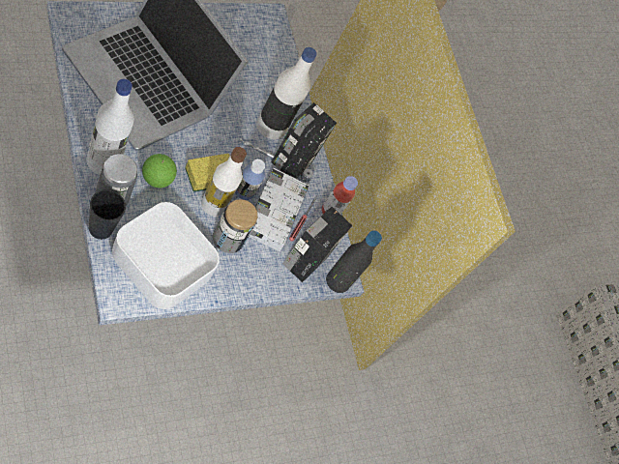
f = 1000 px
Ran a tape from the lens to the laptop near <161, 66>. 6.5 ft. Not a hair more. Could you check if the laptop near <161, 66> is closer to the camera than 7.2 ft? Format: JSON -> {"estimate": true}
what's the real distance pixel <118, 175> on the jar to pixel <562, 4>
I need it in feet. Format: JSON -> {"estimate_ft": 6.5}
